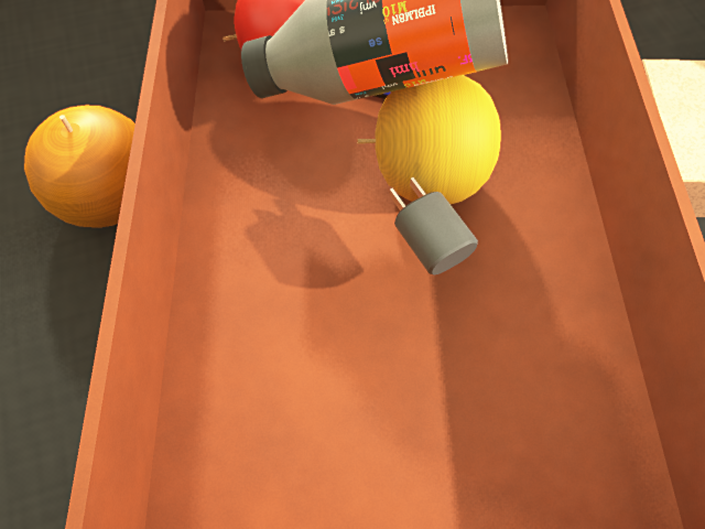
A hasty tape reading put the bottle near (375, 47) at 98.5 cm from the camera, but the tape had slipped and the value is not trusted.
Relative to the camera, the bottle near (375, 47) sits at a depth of 28.1 cm.
